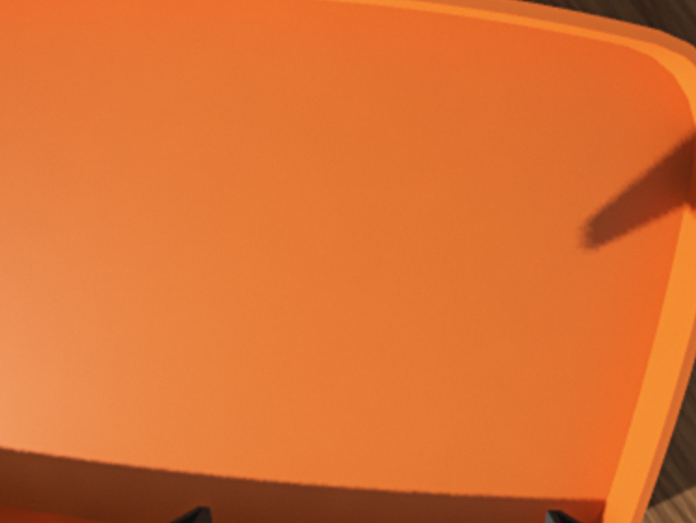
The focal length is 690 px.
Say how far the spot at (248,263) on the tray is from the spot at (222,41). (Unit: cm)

Approx. 6 cm.

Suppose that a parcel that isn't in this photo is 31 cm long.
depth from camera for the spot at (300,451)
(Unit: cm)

Approx. 19 cm.

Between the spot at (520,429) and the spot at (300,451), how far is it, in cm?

Approx. 6 cm.

